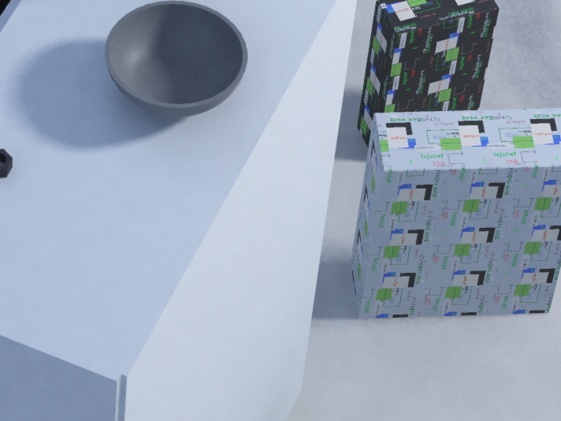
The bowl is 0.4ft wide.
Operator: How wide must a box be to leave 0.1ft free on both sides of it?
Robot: 0.6ft
